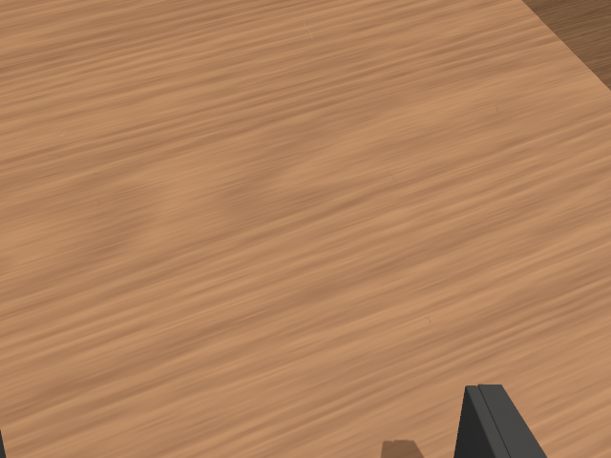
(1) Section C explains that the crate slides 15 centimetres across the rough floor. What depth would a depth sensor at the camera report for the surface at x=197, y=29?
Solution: 20.4 centimetres
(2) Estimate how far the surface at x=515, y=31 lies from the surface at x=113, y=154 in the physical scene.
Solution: 14.1 centimetres
